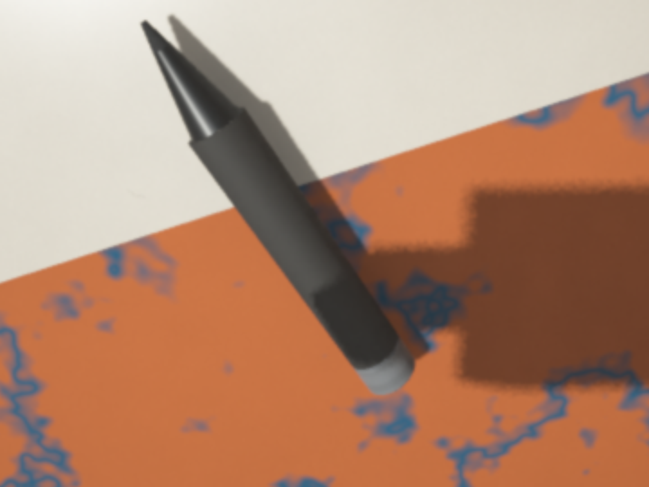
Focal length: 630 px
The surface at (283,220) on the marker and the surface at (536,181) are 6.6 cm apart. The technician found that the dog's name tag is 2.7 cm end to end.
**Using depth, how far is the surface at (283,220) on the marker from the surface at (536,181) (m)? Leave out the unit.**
0.066

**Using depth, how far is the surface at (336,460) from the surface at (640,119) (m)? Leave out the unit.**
0.141

